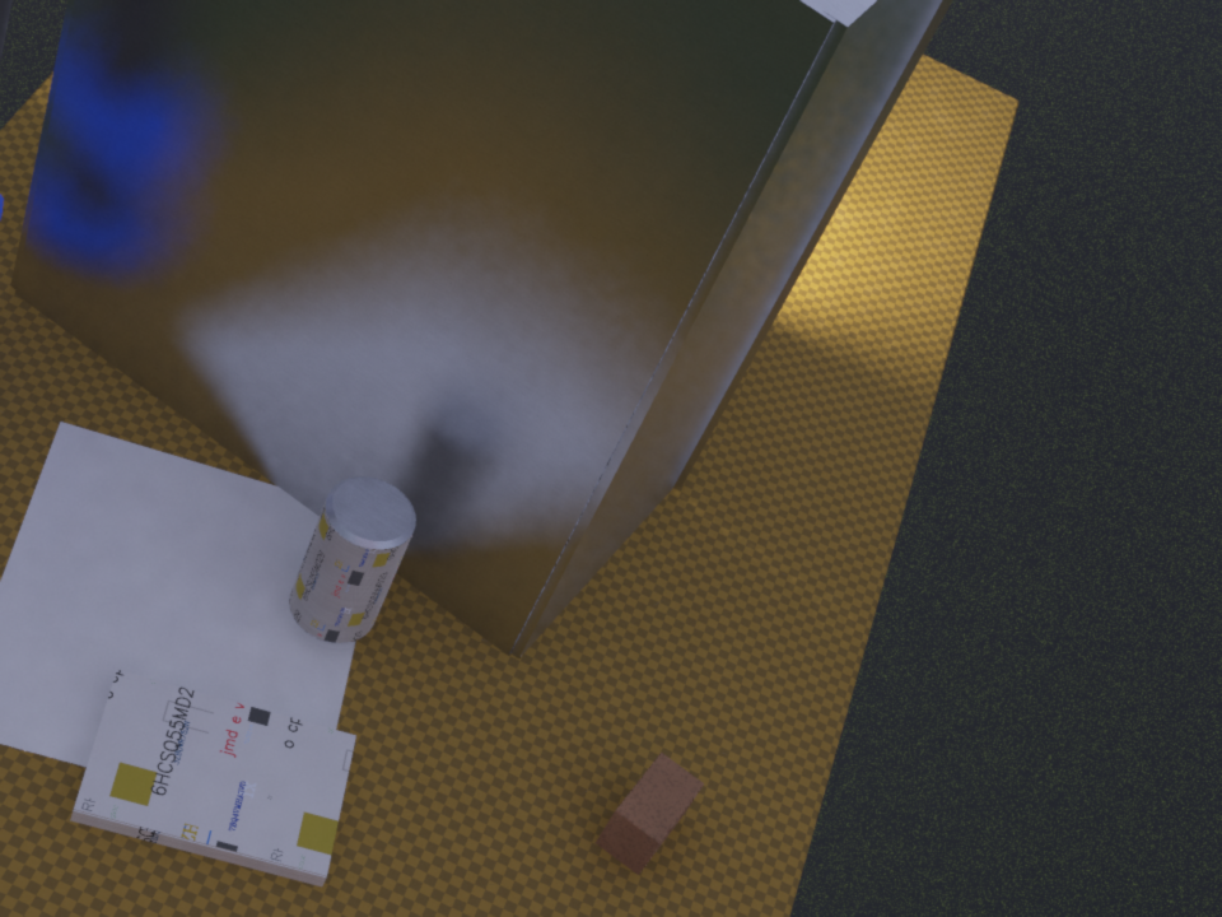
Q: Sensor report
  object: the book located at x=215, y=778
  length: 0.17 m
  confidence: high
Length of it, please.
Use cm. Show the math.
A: True span = 17.0 cm (your figure)
There's nothing to calculate: the length is 17.0 cm.
